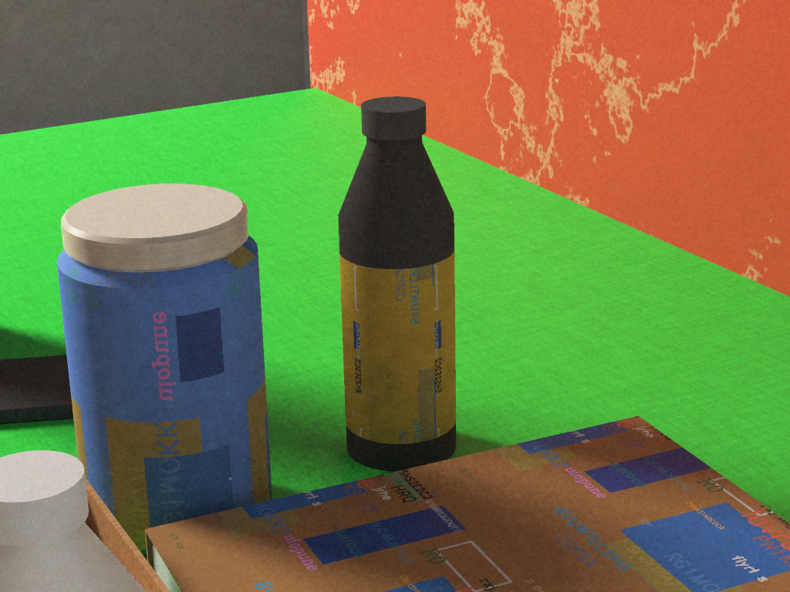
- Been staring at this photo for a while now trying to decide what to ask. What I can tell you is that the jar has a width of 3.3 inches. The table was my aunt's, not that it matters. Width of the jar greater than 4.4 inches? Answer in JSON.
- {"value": false}
